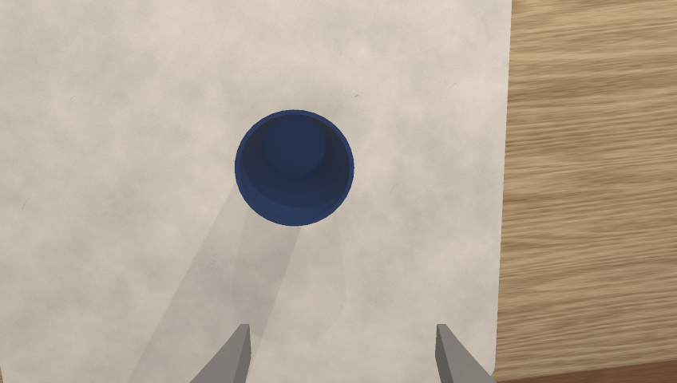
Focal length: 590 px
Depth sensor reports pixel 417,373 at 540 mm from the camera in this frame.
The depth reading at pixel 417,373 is 540 mm.
